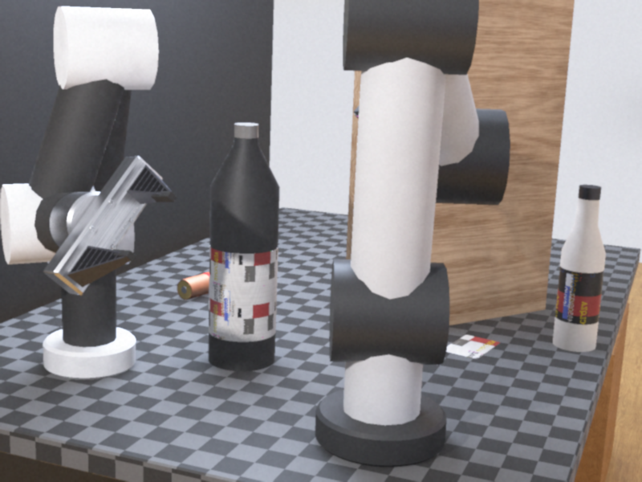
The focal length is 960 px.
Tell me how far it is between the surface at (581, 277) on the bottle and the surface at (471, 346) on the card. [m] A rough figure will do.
0.2 meters
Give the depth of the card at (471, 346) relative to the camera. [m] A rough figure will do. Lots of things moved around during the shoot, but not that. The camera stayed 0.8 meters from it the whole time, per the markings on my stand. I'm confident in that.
0.8 meters
